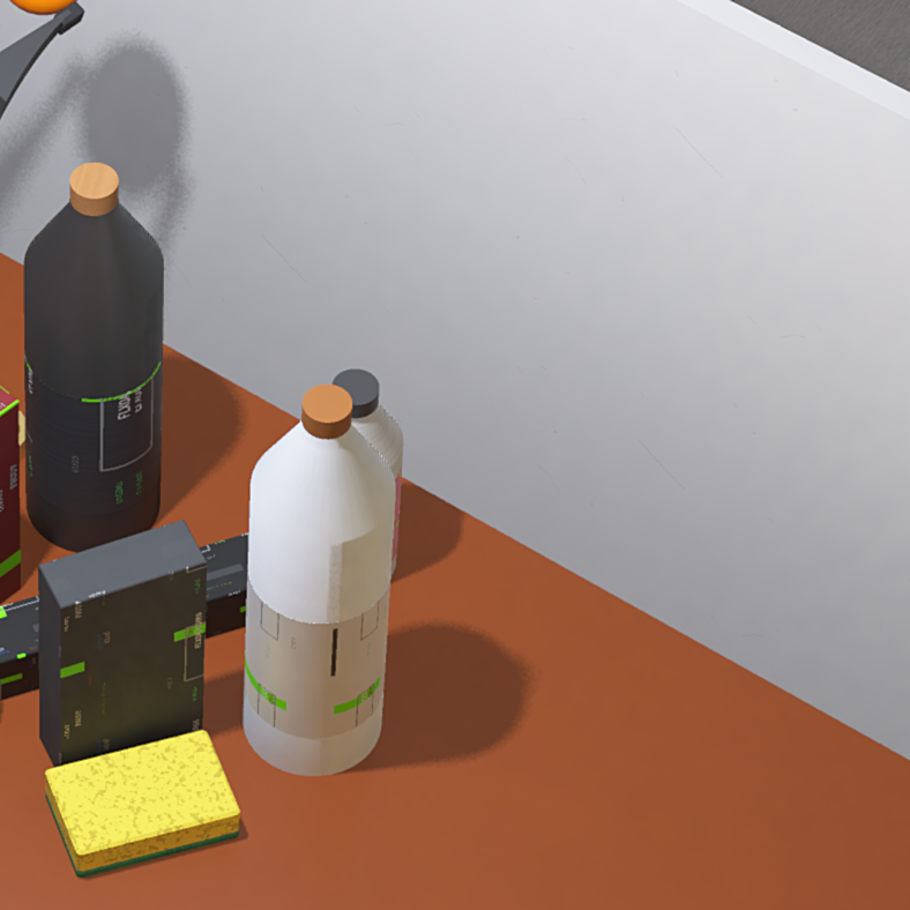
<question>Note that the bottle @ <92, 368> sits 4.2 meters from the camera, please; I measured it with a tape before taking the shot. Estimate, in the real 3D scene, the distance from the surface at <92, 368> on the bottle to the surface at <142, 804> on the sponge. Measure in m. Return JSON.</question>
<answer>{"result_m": 0.3}</answer>
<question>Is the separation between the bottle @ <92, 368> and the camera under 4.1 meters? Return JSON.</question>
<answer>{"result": false}</answer>
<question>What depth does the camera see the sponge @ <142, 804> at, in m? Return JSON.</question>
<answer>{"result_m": 4.2}</answer>
